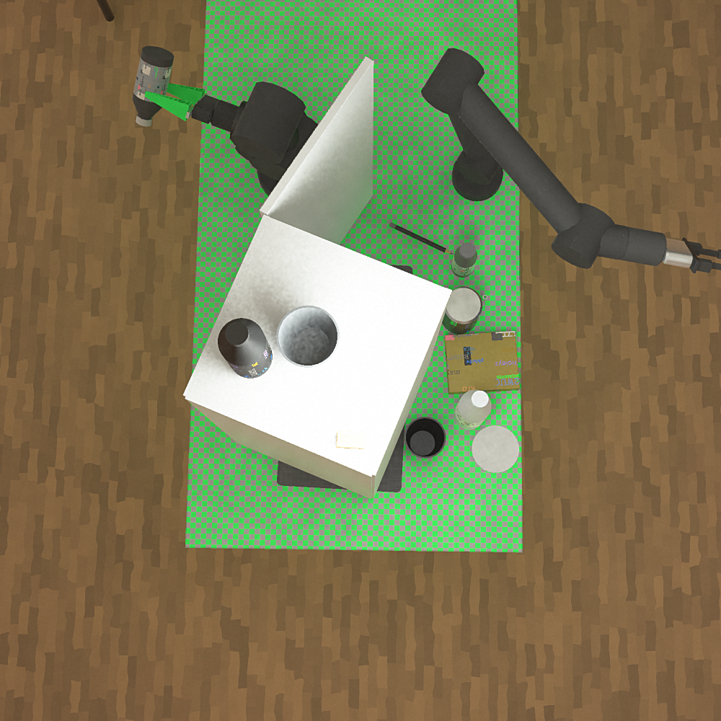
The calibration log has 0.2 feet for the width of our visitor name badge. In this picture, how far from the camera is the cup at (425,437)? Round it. roughly 7 feet
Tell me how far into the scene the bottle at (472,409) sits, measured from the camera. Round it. roughly 7 feet
